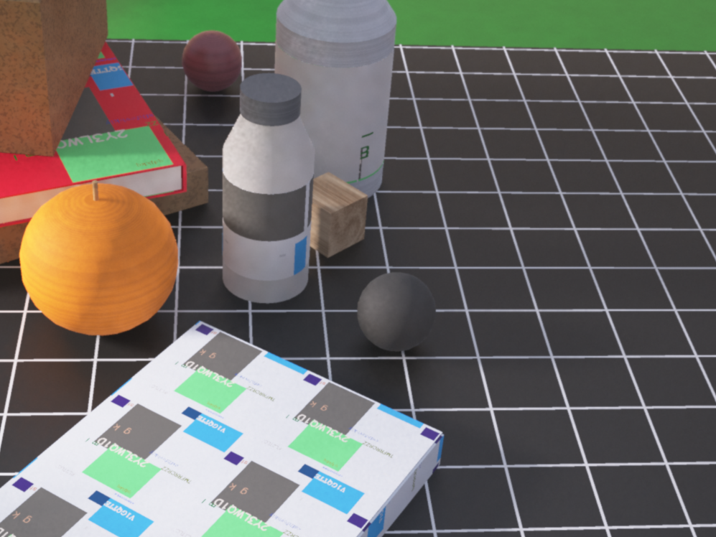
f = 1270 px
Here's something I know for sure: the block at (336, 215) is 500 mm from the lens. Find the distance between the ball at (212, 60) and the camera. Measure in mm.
593 mm

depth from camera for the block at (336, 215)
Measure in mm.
500 mm

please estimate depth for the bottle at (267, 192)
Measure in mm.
453 mm

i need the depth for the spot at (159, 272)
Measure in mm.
442 mm

